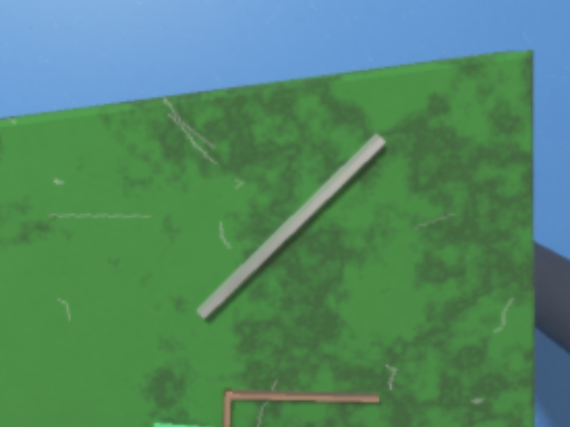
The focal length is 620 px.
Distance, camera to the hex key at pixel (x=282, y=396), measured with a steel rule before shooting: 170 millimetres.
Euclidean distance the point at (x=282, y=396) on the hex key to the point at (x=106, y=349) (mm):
49
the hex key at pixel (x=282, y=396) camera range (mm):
170
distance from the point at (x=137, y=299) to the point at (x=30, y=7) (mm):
639
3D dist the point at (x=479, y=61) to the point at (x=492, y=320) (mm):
67
